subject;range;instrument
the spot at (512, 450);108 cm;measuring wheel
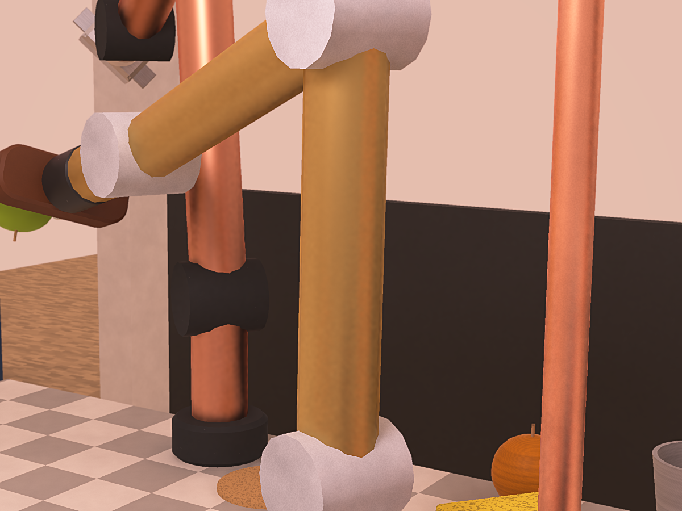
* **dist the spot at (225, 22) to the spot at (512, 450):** 53.1 cm.
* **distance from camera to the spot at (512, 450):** 108 cm.
